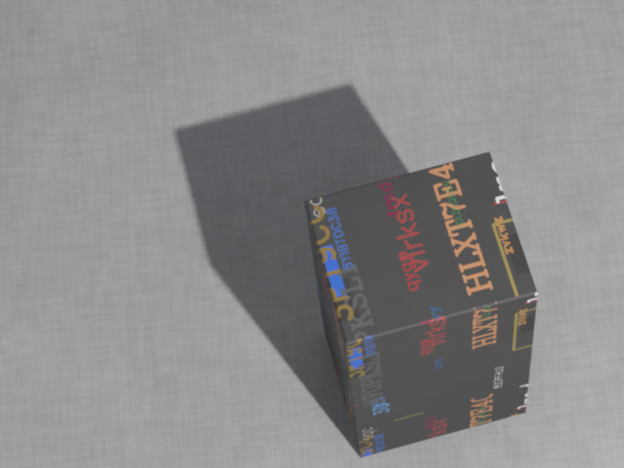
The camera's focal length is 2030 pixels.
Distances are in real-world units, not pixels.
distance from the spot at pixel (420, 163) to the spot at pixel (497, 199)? roughly 17 cm
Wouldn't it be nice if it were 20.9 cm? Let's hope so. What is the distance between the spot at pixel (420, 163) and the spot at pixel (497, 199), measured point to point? roughly 17 cm
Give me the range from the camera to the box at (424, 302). roughly 79.3 cm
